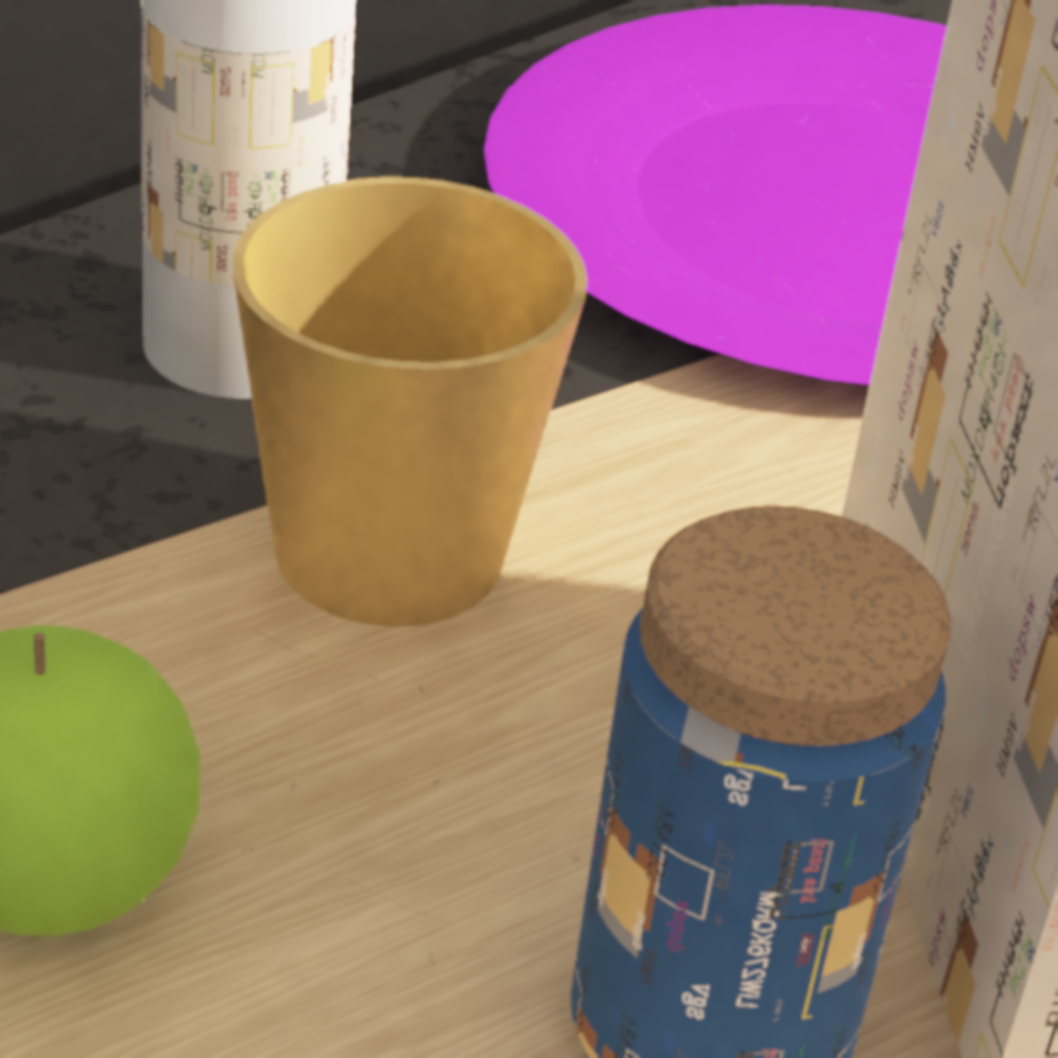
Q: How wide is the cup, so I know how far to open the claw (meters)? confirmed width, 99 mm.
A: 0.099 m
